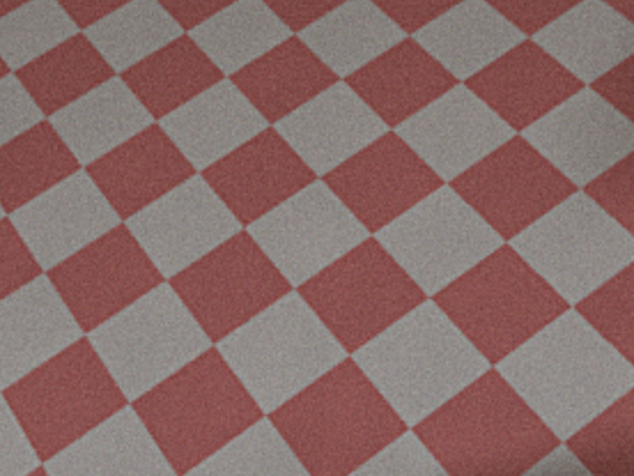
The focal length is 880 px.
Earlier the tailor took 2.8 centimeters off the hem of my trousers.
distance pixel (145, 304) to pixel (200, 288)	2.6 centimeters
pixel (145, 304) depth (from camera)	41 centimeters
